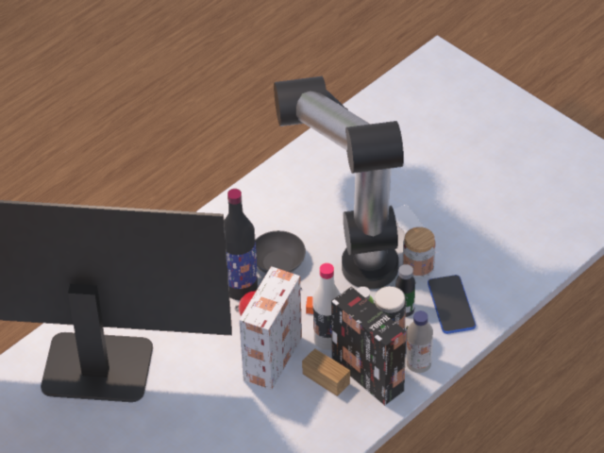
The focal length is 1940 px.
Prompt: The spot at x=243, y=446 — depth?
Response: It's about 3.96 m away.

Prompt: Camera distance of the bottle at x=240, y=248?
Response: Somewhere near 4.1 m.

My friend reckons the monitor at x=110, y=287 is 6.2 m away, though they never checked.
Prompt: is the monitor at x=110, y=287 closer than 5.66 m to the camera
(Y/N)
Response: Y.

